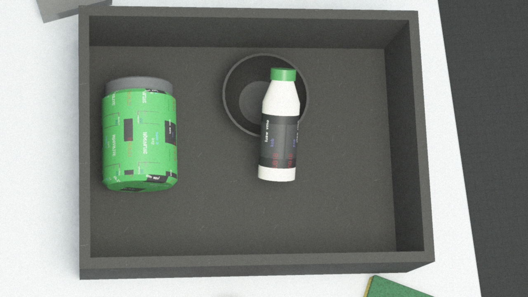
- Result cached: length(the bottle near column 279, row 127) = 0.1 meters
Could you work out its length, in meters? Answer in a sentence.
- The span of the bottle near column 279, row 127 along its longest direction is 0.1 meters.
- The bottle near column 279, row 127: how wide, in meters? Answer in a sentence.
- The width of the bottle near column 279, row 127 is 0.03 meters.
